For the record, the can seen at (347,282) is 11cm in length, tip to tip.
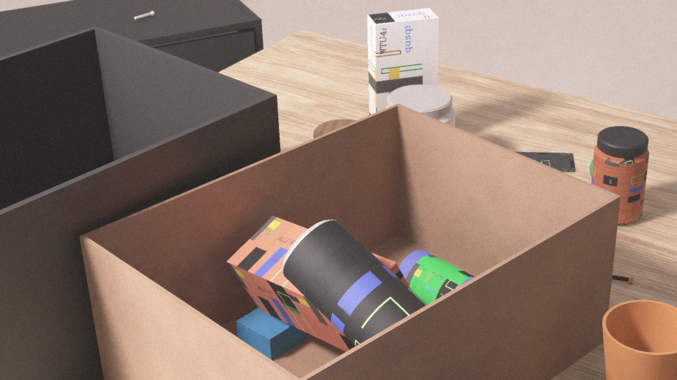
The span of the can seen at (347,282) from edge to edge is 6cm.
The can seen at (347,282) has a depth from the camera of 95cm.
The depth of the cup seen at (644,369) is 103cm.
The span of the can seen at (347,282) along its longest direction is 11cm.
